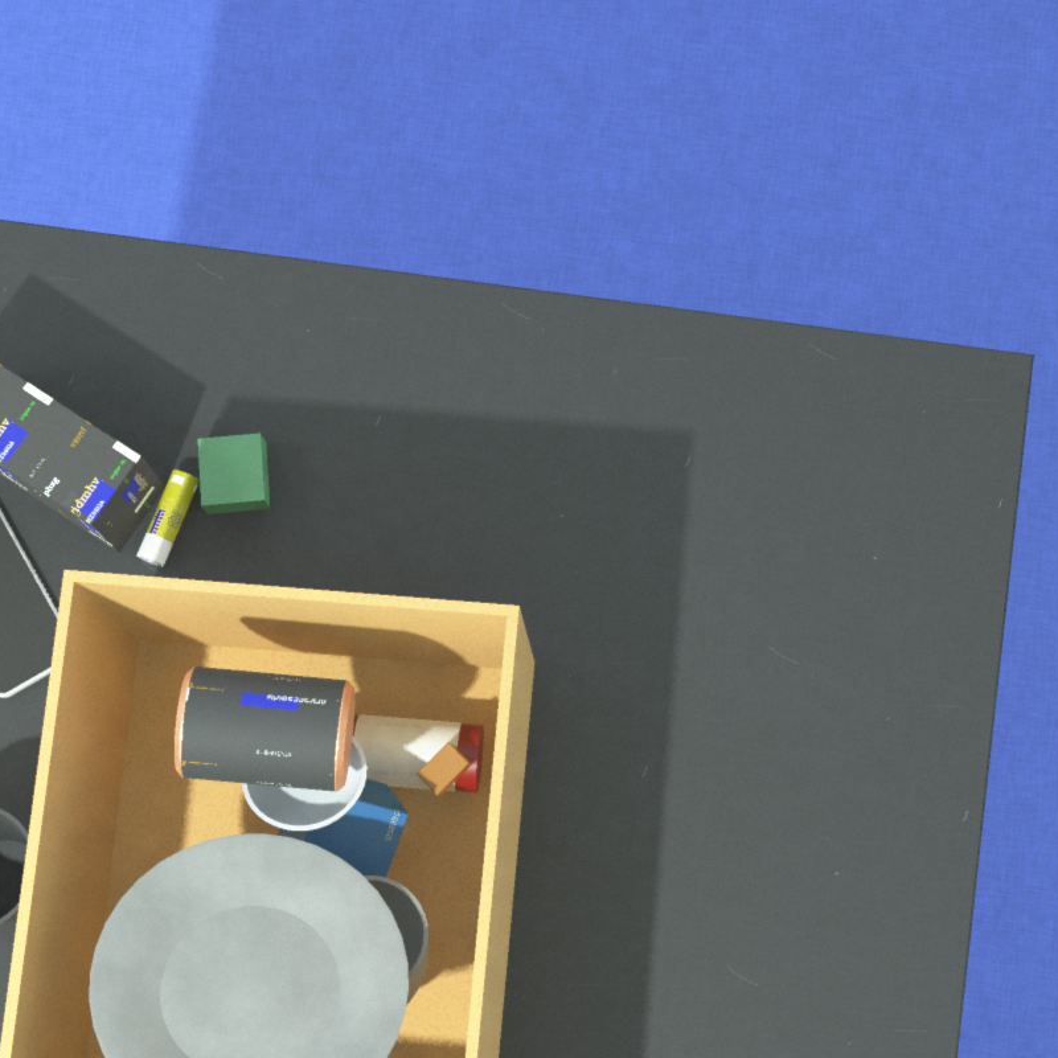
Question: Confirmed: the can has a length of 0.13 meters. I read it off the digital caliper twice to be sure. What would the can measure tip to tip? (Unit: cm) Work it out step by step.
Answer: Actual size ~ 13.0 cm (your figure)
So the length is 13.0 cm.
